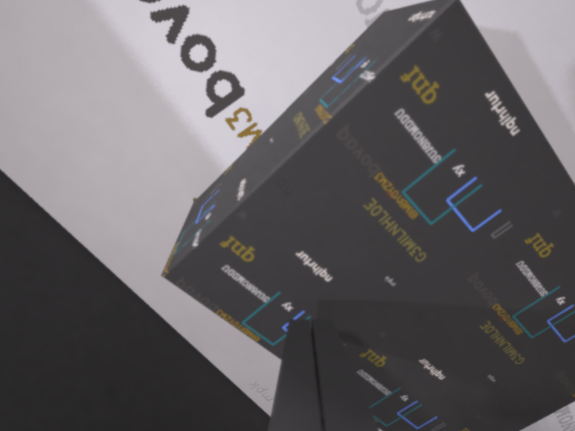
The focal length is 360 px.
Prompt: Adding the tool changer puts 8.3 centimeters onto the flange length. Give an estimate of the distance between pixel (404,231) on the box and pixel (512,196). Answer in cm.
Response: Straight line: 3.4 cm.

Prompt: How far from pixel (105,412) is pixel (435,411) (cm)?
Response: My estimate is 13.5 cm.

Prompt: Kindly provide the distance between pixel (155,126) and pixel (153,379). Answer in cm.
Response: ~11.8 cm

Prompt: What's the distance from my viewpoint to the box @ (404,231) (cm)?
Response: The depth is 11.3 cm.

